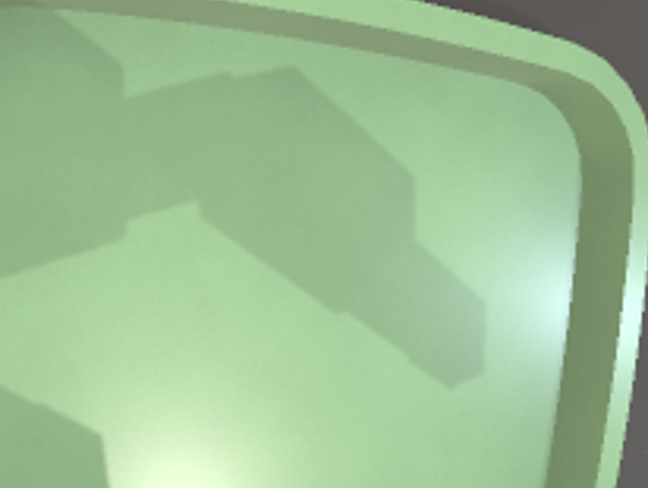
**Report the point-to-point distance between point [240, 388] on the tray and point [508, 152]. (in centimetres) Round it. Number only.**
8

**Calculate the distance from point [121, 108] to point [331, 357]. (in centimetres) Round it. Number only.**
7

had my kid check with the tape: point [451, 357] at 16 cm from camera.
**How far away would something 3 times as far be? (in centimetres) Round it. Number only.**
48

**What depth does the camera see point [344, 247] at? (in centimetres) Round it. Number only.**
15

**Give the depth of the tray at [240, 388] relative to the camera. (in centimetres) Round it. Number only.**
14

